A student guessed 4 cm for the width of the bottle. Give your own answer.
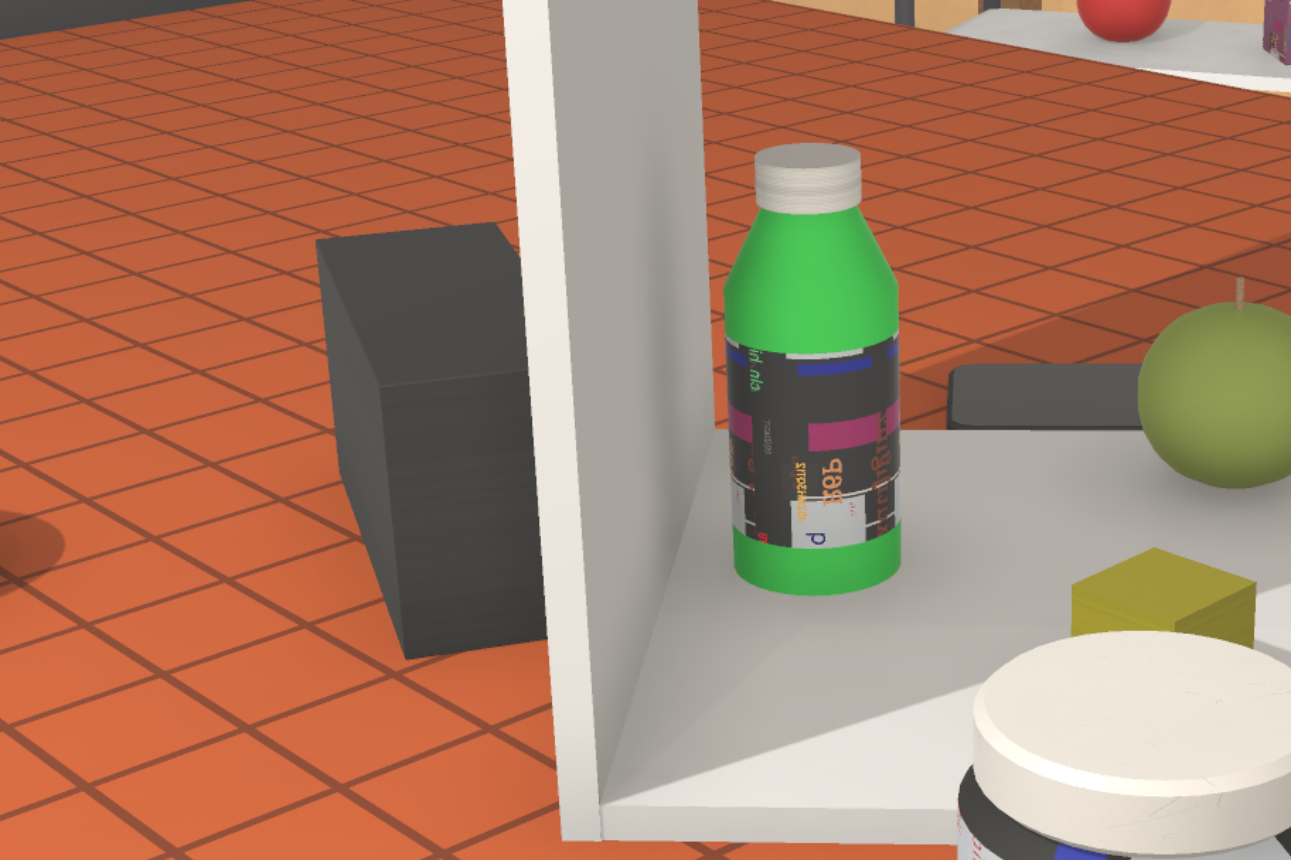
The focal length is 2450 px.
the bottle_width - 5 cm
